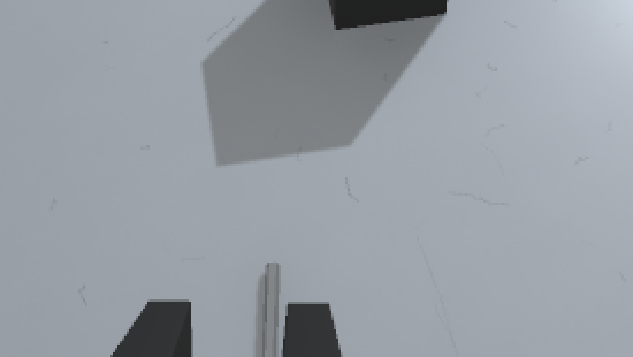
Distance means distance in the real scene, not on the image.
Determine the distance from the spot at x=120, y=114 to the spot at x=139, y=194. 26 mm
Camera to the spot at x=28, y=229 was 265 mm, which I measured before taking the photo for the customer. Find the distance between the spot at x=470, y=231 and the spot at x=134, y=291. 83 mm
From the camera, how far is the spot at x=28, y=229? 265 mm
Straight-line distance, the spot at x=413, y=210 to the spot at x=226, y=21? 80 mm
